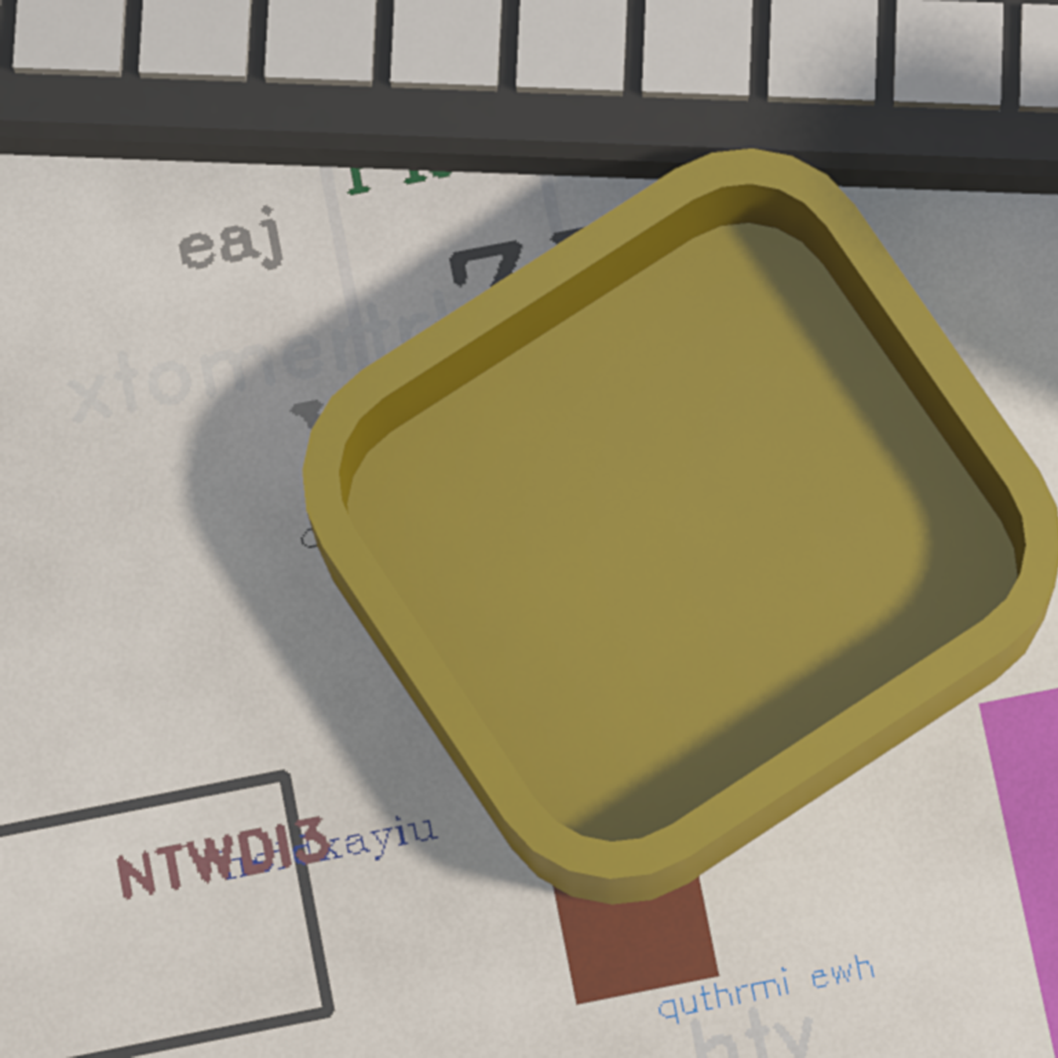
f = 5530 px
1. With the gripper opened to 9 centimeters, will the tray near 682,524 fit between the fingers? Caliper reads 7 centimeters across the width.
Yes
